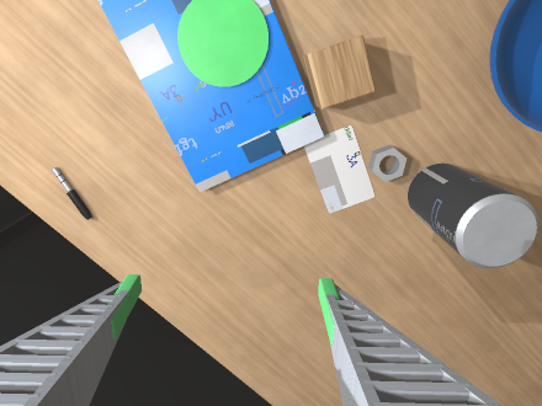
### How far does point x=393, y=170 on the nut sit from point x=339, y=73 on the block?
0.128 m

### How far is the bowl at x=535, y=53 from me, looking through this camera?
0.396 m

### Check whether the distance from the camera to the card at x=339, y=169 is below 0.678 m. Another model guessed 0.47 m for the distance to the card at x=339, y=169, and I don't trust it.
yes

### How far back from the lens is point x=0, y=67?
0.391 m

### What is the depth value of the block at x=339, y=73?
0.353 m

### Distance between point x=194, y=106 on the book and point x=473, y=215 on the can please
0.272 m

